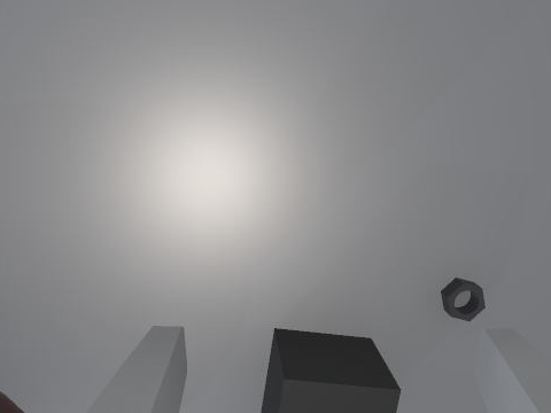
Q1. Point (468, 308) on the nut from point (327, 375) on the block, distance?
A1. ~4.8 centimetres

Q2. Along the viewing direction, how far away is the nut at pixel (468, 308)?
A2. The camera is 15 centimetres from the nut at pixel (468, 308).

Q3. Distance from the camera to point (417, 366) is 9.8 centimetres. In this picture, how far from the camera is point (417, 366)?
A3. 9.8 centimetres.

